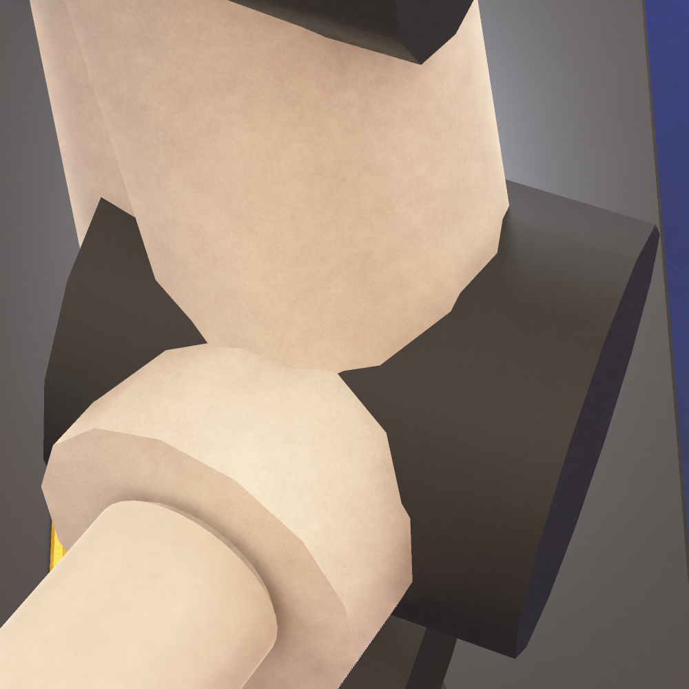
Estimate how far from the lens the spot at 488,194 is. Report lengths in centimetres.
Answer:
39
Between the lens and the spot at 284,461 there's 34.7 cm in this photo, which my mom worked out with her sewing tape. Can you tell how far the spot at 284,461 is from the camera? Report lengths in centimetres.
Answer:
34.7
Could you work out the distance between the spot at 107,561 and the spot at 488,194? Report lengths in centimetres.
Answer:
9.9
